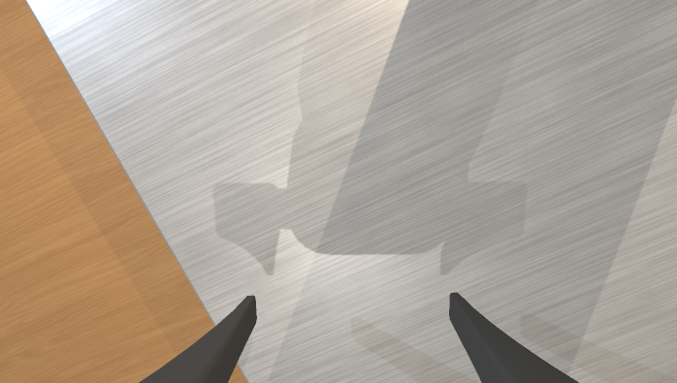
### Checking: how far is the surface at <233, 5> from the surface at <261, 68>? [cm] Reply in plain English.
Around 3 cm.

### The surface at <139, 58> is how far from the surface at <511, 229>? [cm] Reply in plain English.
~17 cm

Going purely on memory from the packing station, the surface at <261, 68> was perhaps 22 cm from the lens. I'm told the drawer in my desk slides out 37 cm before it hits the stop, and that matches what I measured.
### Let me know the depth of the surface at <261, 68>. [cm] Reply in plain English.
Roughly 16 cm.

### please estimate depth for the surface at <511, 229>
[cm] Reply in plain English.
16 cm, roughly.

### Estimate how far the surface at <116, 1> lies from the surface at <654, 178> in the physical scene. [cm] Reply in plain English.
~23 cm

